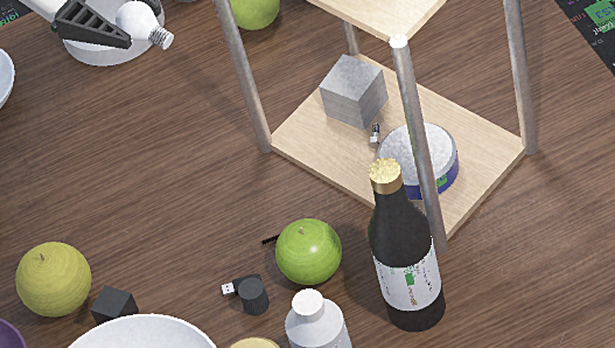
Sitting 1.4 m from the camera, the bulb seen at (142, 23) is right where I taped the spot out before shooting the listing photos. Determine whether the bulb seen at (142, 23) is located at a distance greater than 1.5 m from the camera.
No

